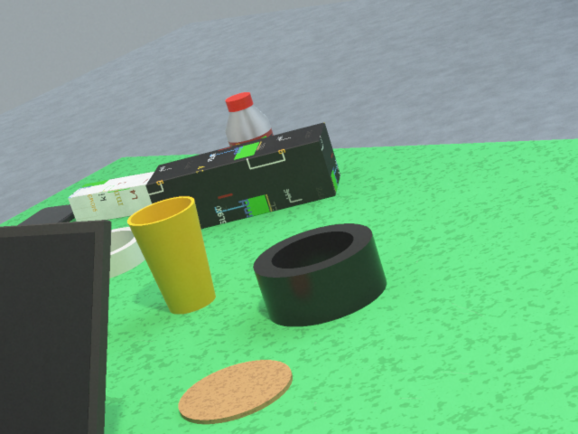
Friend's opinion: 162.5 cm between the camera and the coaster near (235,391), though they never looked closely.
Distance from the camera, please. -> ~110.5 cm
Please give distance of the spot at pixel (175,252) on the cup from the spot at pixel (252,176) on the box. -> ~25 cm
